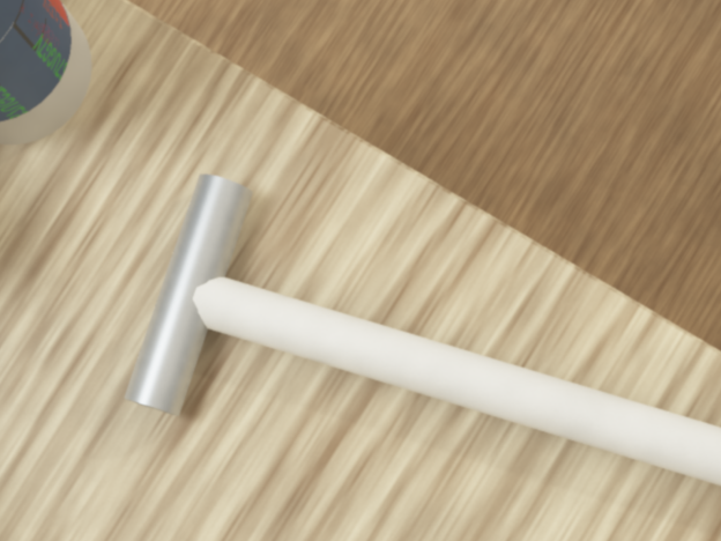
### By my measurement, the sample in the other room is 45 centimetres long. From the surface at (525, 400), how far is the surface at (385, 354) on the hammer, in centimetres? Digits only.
6.6

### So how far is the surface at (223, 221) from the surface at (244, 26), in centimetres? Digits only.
87.3

